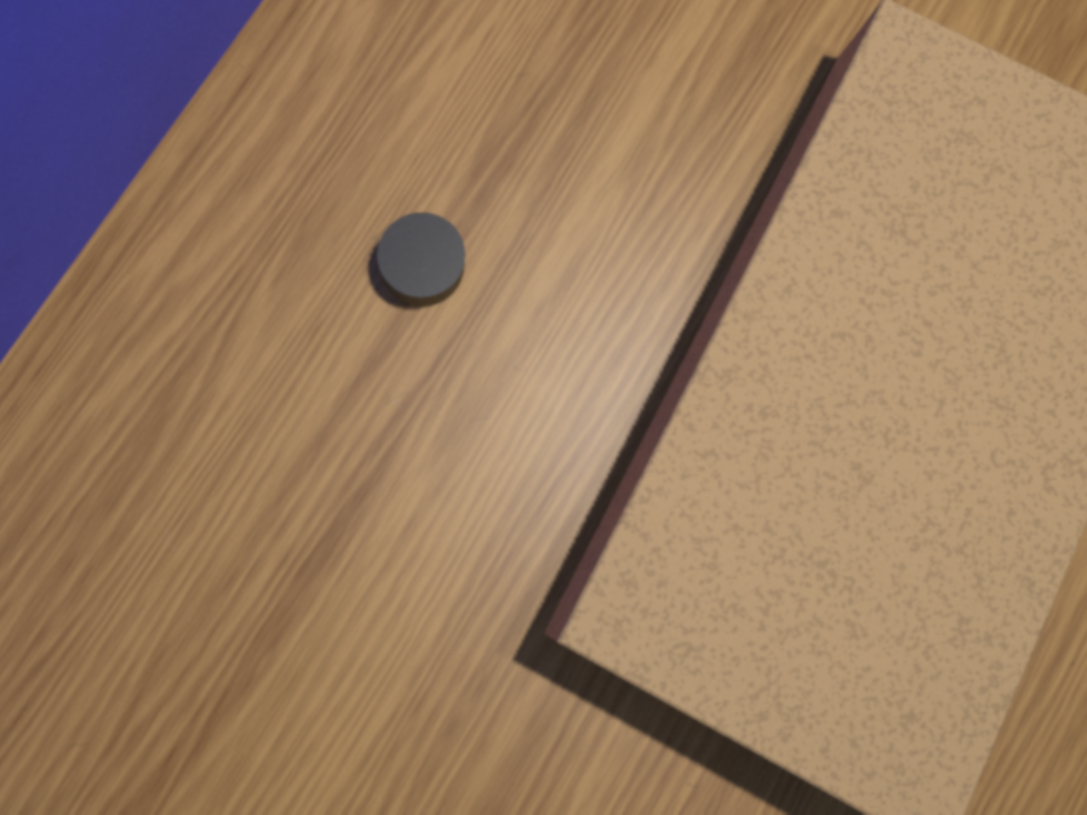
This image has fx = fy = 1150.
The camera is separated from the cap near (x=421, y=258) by 38.6 cm.
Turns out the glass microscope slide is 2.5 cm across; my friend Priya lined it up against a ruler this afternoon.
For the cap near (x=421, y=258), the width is 2.9 cm.
